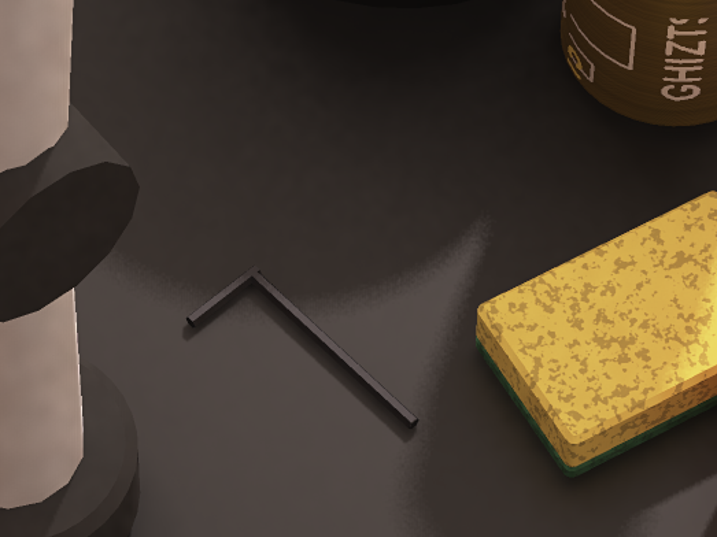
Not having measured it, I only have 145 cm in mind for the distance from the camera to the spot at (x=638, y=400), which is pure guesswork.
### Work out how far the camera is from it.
About 174 cm.

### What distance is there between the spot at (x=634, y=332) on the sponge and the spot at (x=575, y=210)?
About 7 cm.

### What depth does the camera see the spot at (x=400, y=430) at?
About 176 cm.

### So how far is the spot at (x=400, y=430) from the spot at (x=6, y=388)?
About 17 cm.

